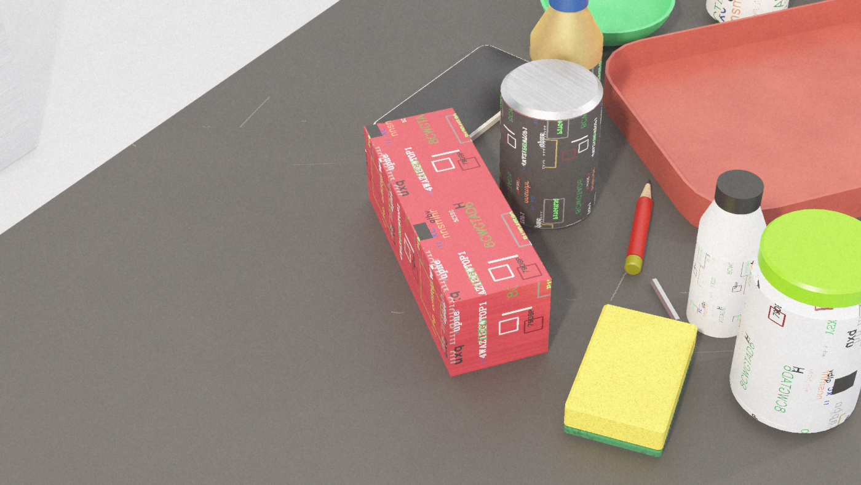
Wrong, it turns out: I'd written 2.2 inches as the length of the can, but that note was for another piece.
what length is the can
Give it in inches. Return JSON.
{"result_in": 5}
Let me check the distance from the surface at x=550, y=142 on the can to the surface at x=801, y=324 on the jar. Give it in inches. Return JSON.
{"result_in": 9.5}
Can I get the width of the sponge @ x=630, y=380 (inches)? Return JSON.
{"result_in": 2.6}
